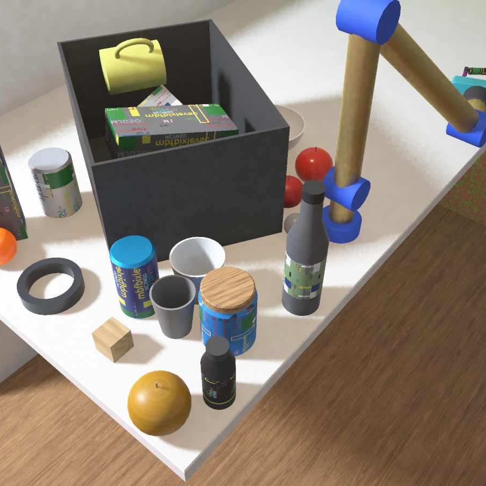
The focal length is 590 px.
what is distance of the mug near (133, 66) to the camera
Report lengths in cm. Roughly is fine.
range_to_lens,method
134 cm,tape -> 134 cm.
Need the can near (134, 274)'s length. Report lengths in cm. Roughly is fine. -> 17 cm.
